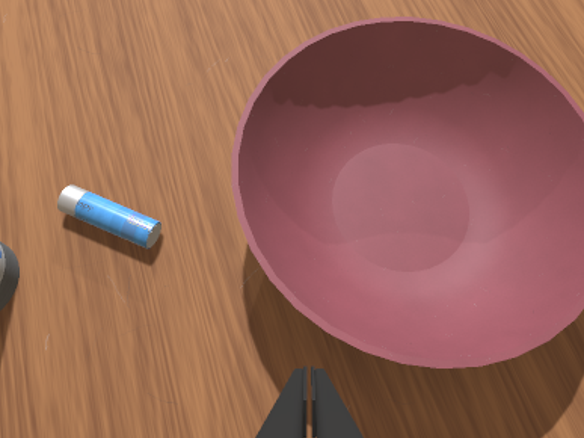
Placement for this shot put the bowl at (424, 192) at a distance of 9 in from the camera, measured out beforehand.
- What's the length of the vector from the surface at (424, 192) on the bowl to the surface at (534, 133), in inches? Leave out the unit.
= 2.1
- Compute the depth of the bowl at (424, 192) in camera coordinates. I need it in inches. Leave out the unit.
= 9
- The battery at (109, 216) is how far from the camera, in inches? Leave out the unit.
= 8.3
